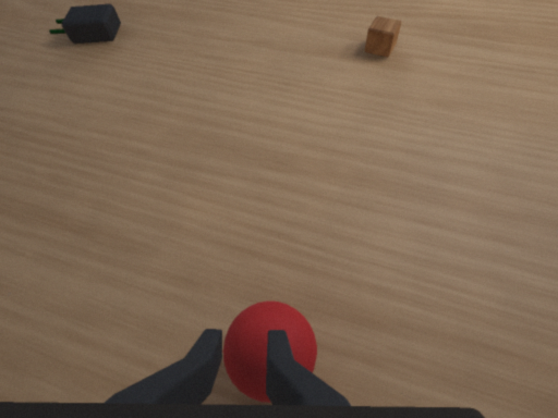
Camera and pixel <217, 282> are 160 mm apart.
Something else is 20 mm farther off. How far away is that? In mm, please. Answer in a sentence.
That comes to 180 mm.
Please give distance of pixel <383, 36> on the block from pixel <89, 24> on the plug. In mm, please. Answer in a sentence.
I get 221 mm.
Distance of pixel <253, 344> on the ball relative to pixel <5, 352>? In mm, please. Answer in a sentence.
It comes to 117 mm.
